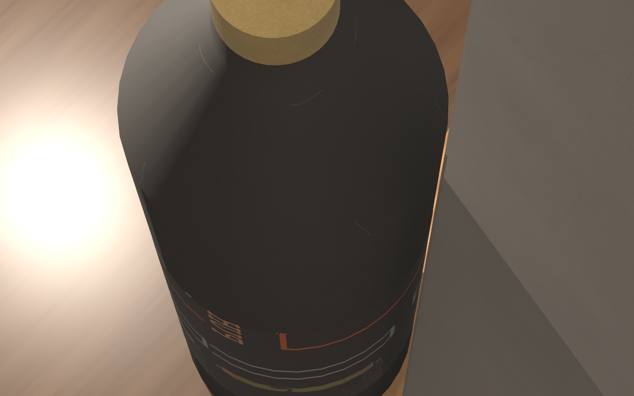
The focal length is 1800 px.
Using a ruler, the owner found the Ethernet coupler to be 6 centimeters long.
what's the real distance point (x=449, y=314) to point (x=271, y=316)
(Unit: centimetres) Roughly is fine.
6 centimeters

